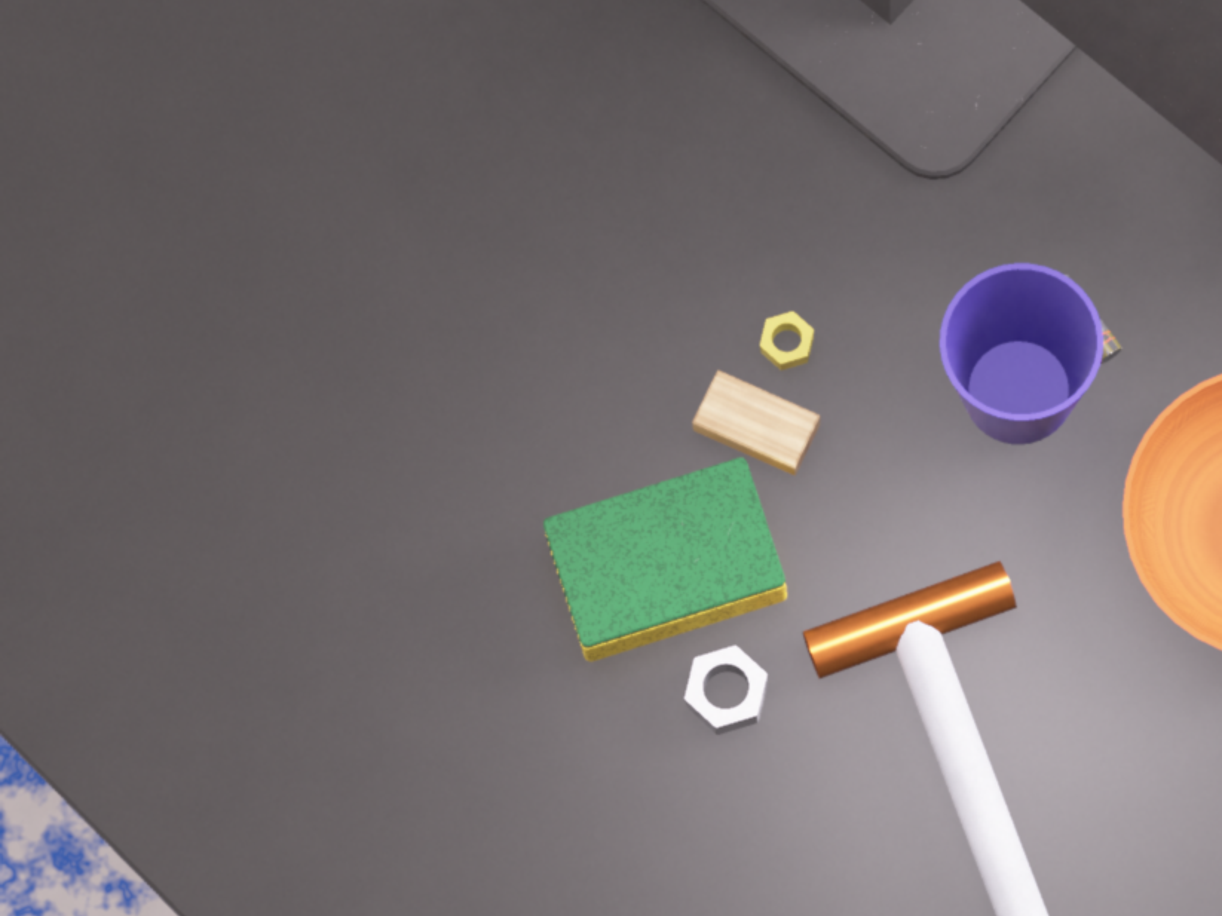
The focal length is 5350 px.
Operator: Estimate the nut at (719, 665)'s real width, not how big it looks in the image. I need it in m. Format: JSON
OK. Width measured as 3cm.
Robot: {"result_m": 0.03}
